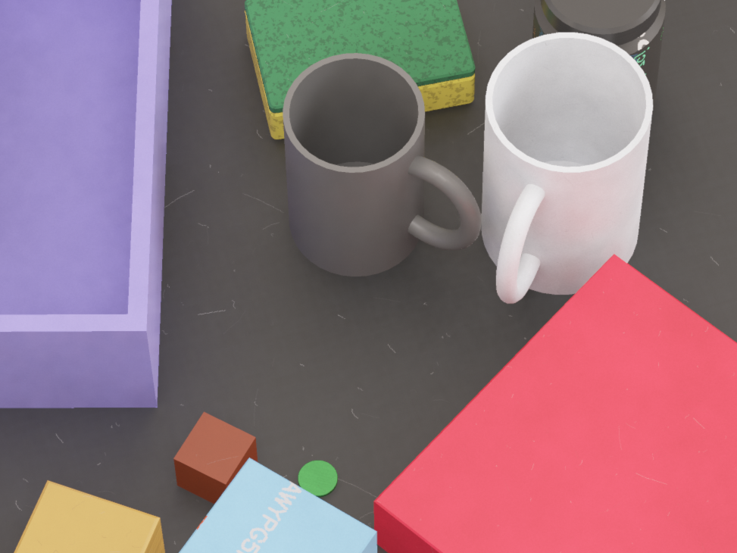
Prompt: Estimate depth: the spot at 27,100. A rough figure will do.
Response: 1.7 meters, roughly.

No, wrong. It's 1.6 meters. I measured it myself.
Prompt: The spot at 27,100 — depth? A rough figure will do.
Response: That's given as 1.6 meters.

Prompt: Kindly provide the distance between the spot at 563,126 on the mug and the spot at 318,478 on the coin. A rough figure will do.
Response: Straight line: 0.2 meters.

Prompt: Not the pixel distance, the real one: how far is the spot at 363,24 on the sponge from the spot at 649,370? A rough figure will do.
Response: It comes to 0.2 meters.

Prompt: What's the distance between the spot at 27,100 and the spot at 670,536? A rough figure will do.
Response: Straight line: 0.4 meters.

